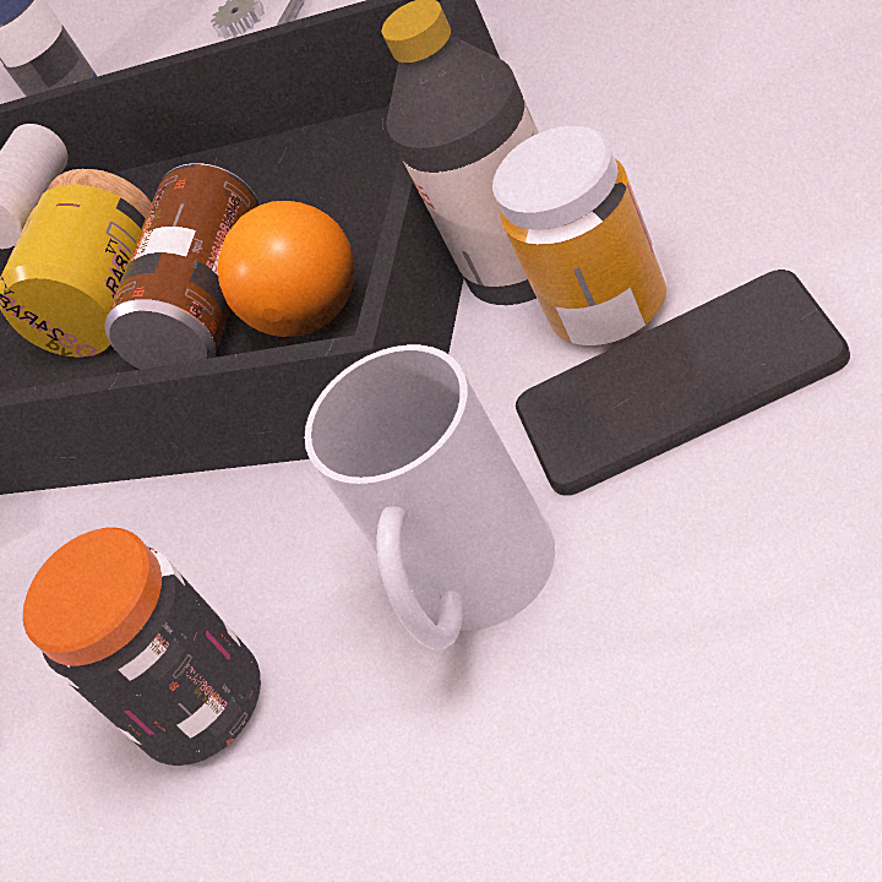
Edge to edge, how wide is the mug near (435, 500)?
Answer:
6.9 centimetres
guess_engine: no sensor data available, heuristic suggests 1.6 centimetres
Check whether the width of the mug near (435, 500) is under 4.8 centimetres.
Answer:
No
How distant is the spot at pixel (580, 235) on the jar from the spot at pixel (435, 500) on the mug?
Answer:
16 centimetres
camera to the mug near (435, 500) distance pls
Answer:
55.9 centimetres
